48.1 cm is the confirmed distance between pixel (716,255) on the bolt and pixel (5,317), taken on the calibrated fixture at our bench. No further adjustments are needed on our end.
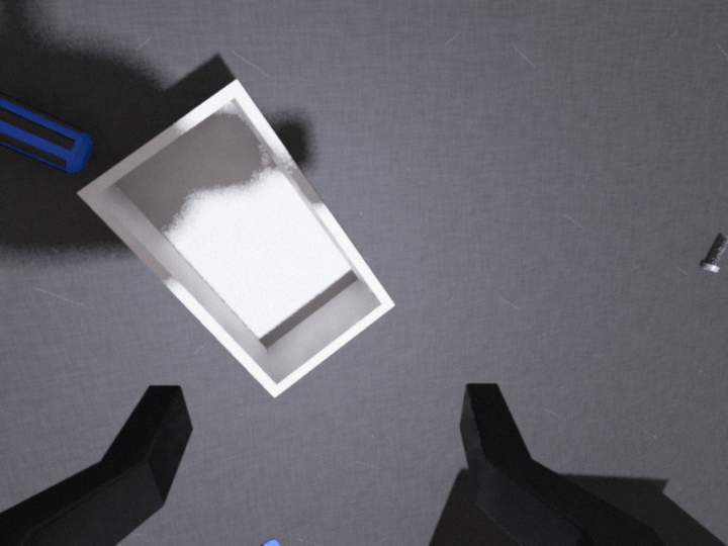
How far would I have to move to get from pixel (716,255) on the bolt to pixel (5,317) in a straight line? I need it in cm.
48.1 centimeters.
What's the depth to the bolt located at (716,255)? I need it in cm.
Roughly 37.5 centimeters.
